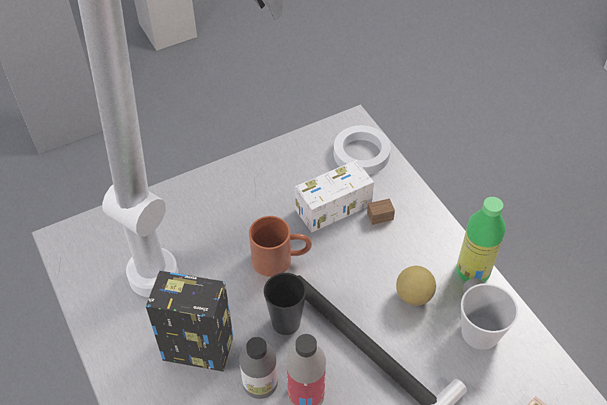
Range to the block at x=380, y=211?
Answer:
139 centimeters
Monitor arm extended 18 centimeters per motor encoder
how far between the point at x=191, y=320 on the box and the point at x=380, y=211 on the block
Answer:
44 centimeters
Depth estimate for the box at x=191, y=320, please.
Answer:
112 centimeters
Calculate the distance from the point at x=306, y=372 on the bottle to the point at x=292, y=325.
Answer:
16 centimeters
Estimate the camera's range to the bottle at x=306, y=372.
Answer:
109 centimeters
